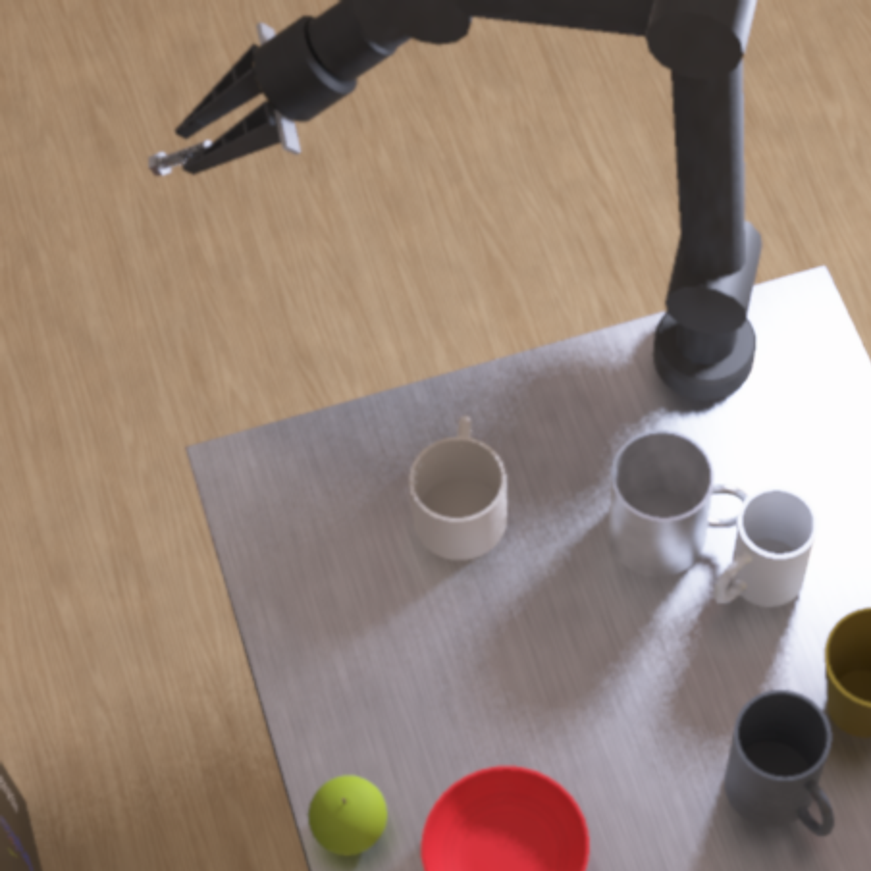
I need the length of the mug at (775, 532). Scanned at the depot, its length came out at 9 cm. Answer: 9 cm.
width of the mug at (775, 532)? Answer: 6 cm.
